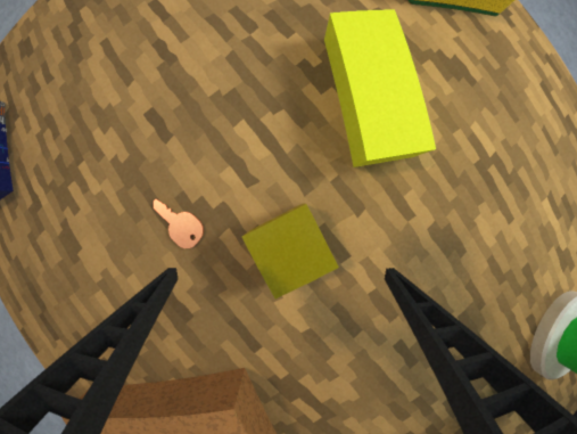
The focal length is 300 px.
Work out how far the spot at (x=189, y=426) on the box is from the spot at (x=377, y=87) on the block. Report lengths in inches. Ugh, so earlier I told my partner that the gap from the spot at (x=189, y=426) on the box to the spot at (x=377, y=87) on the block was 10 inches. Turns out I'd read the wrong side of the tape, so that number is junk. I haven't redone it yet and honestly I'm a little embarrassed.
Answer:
About 9.2 inches.
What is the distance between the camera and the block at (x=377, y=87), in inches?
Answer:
About 6.2 inches.
